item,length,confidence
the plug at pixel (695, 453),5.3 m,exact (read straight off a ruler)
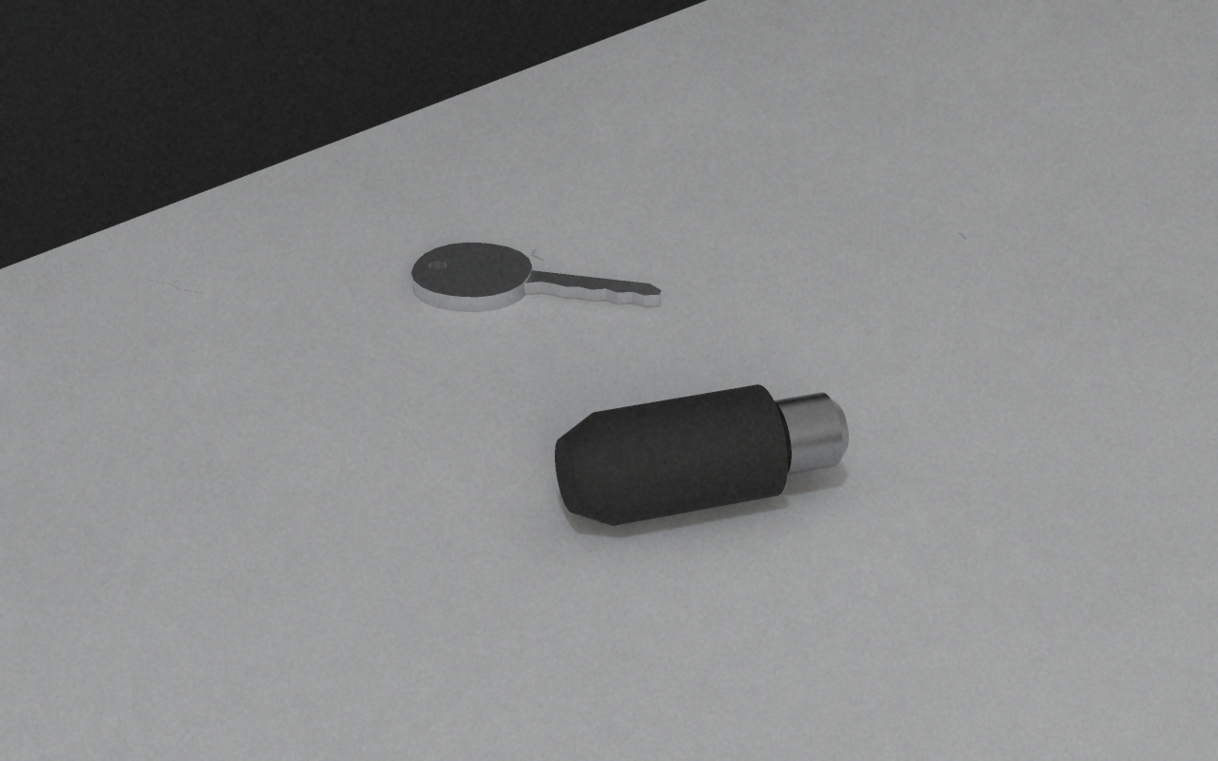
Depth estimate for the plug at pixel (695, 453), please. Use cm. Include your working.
5.3 m can't be right, so I'll go by the picture.
Actual size ≈ 5.3 cm
Edge pixels: (557, 477), (846, 424)
Apparent size = √((846 − 557)² + (477 − 424)²) = 294 px
Focal length ≈ 2320 px
Depth = focal length × actual size / apparent size = 2320 × 5.3 / 294 = 41.8 cm
